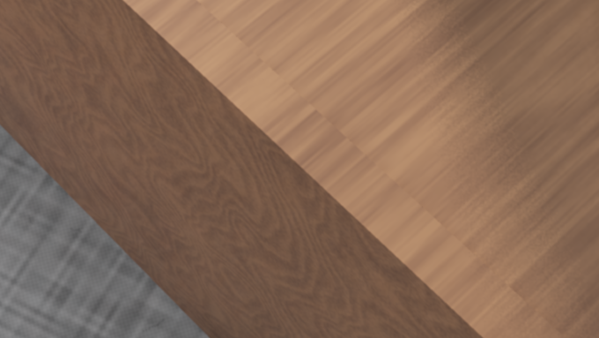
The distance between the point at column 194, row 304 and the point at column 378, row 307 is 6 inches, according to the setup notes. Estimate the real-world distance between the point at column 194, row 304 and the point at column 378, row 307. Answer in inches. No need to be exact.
6 inches
